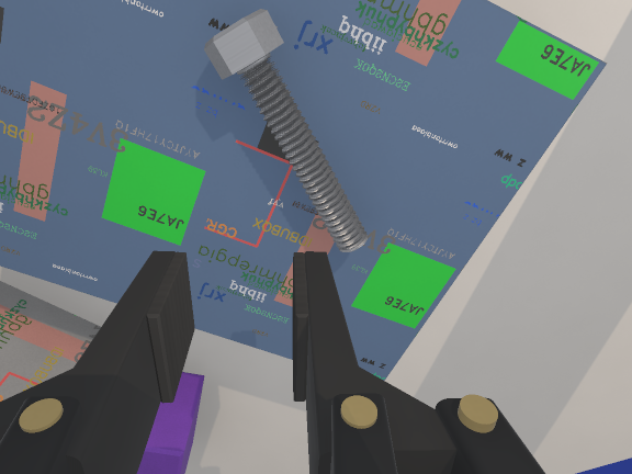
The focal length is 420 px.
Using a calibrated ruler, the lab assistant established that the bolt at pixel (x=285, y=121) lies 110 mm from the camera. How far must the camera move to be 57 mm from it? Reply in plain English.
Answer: That would be 53 mm.
